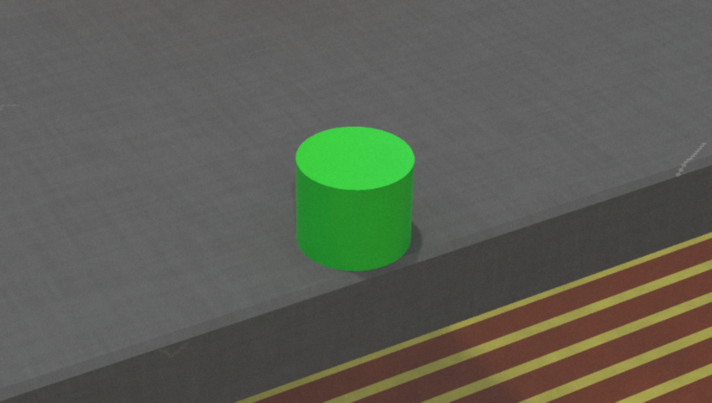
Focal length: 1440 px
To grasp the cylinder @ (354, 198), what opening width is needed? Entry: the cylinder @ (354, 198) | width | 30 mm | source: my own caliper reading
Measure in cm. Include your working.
True size = 3.0 cm (given)
So the width is 3.0 cm.
